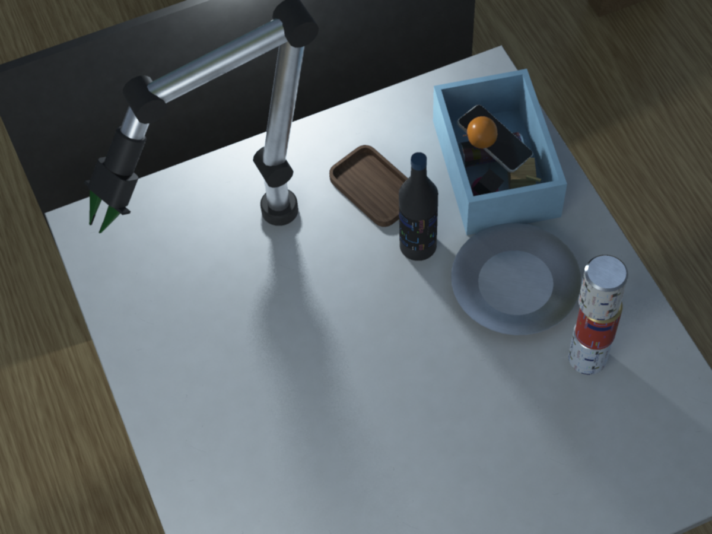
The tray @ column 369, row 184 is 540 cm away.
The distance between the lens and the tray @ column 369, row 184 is 540 cm.
